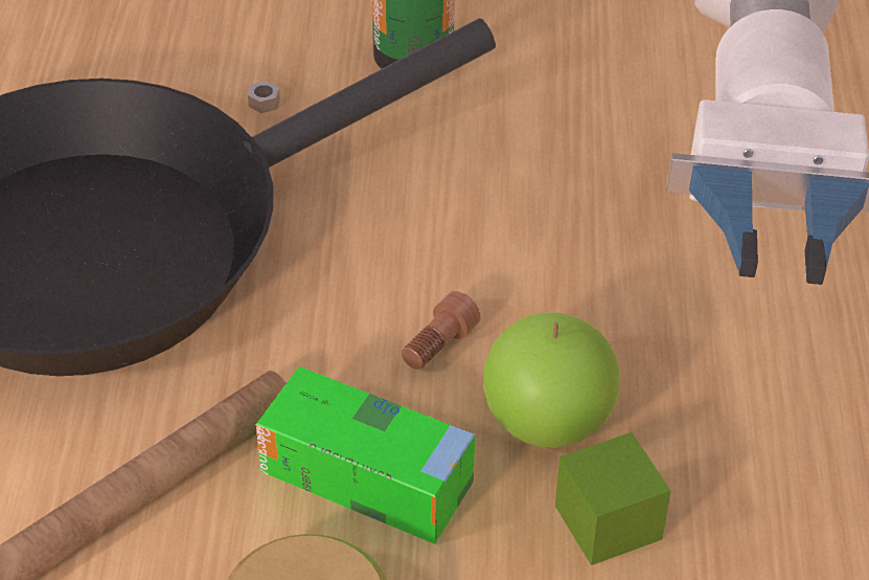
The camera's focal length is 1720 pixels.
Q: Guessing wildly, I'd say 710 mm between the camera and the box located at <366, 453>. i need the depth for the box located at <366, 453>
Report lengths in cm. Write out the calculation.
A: True size ≈ 11.5 cm
Endpoints: (266, 411), (465, 493)
Size in the image = sqrt((465 - 266)^2 + (493 - 411)^2) = 215 px
Depth = focal length * true size / size in the image = 1720 * 11.5 / 215 = 92.0 cm
